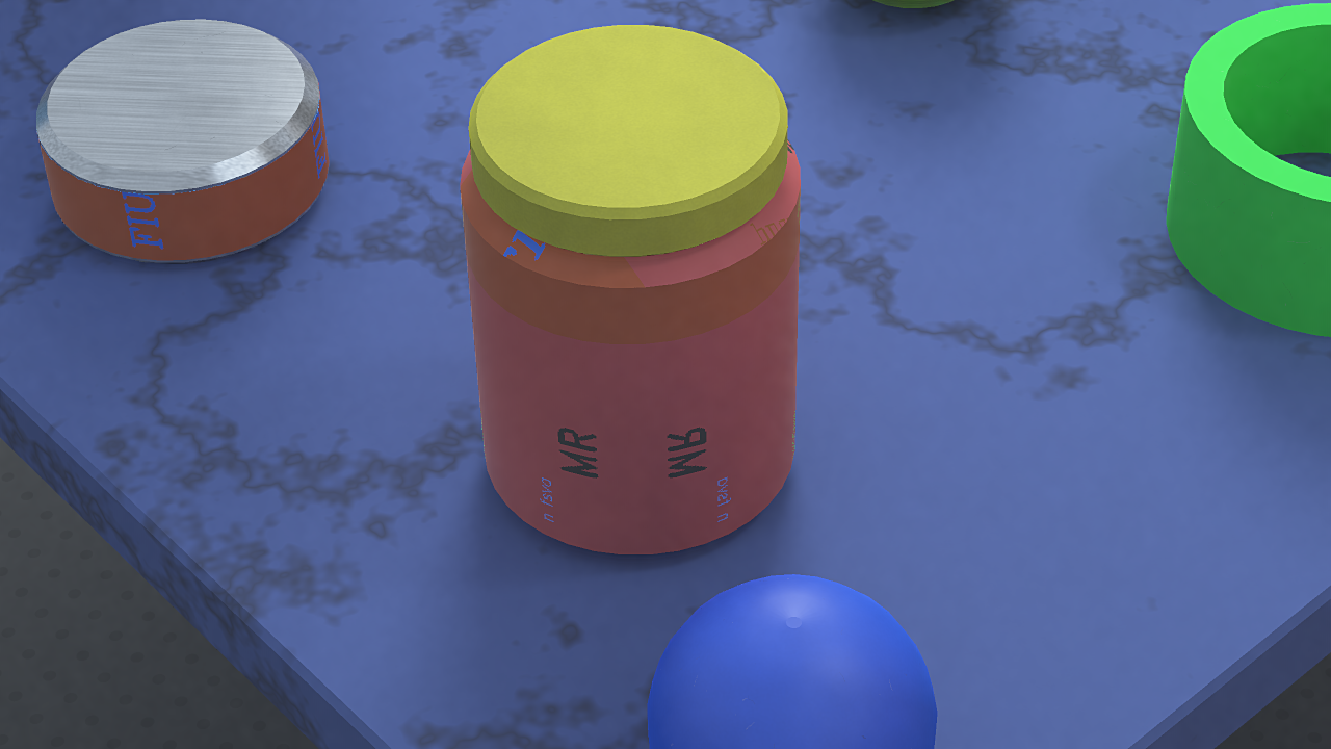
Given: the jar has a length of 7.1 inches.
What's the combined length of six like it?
42.6 inches
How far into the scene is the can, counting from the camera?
About 39.5 inches
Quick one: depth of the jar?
About 31.8 inches
